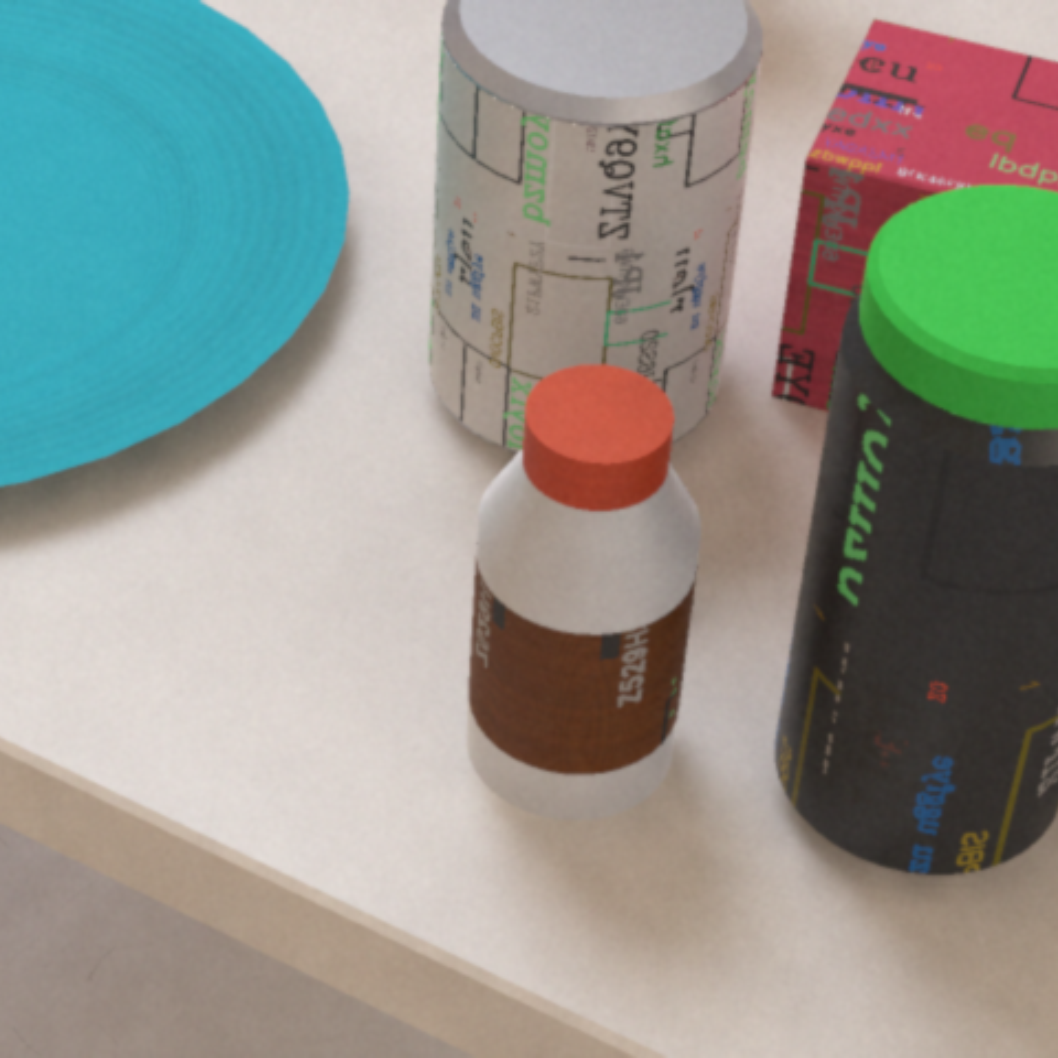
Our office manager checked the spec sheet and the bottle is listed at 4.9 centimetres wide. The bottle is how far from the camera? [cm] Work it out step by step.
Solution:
Actual size ≈ 4.9 cm (as stated)
Endpoints: (475, 583), (690, 601)
Size in pixels = √((690 - 475)² + (601 - 583)²) = 216 px
Focal length ≈ 2940 px
Distance = focal length · actual size / size in pixels = 2940 · 4.9 / 216 = 66.7 cm
